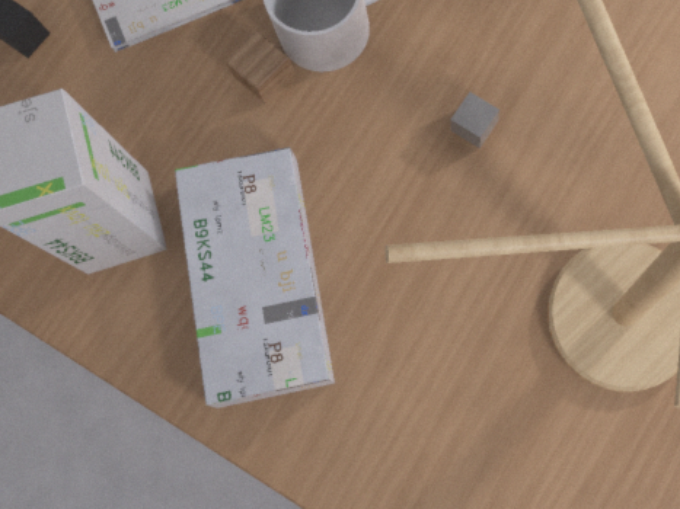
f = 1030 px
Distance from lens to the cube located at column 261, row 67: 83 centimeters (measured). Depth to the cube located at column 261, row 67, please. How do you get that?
Distance from the camera ≈ 83.0 cm (given)
So the depth is 83.0 cm.
